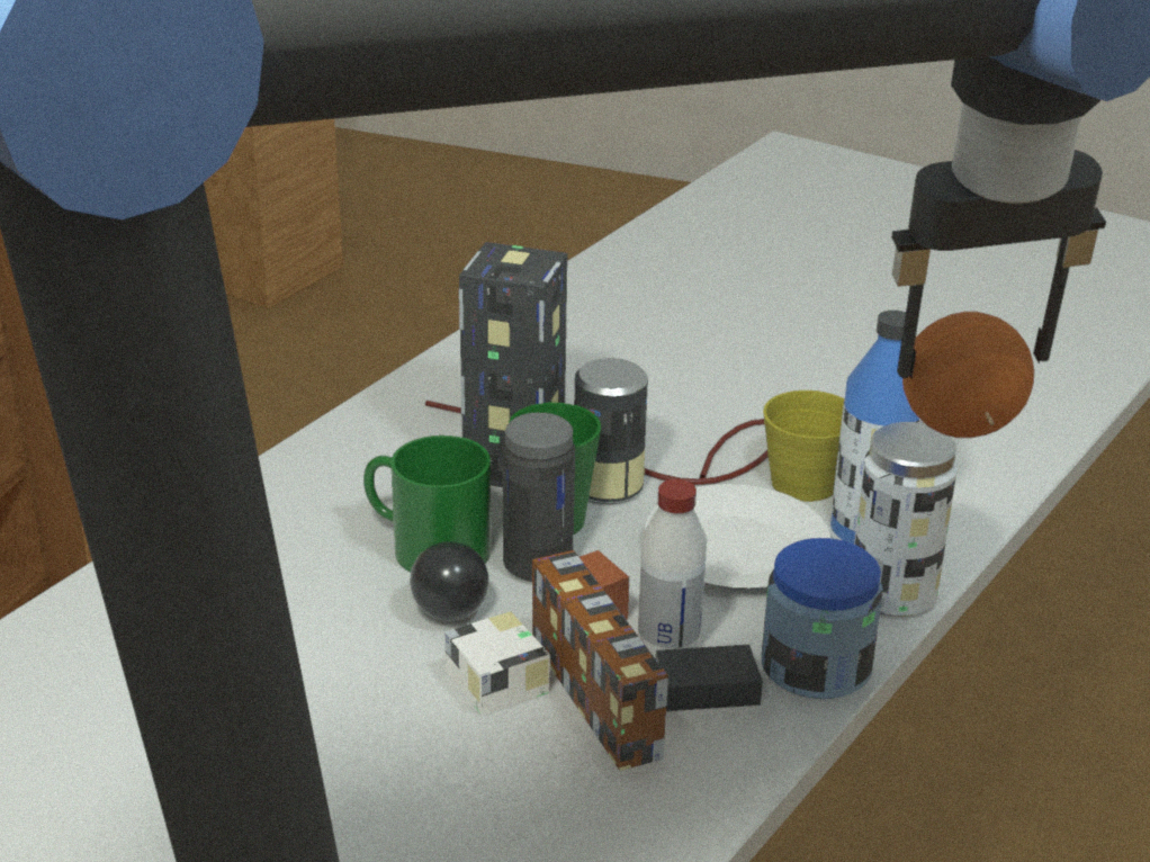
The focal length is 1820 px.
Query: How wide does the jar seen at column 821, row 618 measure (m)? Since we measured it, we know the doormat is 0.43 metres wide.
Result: 0.09
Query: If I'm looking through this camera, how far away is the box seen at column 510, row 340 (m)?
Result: 1.62
